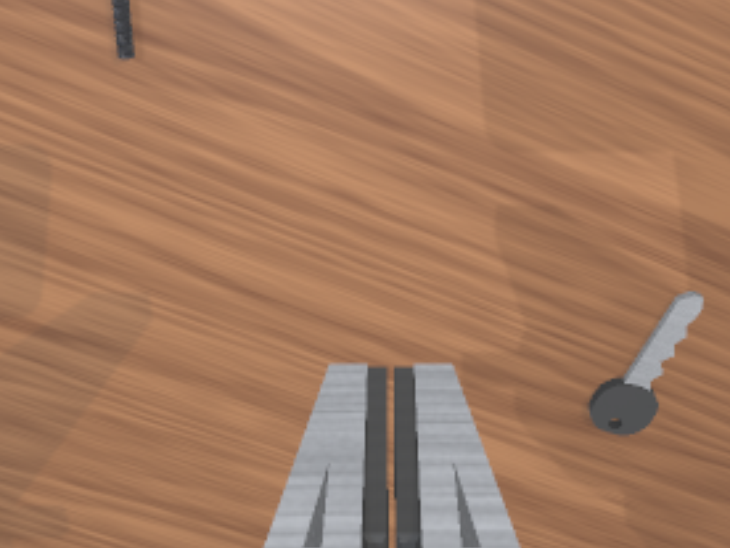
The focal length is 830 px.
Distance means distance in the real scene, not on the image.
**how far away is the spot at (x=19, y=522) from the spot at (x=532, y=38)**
~218 mm

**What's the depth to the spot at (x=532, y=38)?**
~184 mm

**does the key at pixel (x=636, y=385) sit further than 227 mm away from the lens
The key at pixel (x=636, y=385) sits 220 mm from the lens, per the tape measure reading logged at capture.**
No

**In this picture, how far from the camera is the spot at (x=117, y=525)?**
~259 mm

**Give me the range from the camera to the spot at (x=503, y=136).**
~185 mm

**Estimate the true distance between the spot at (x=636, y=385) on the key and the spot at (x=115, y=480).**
~148 mm

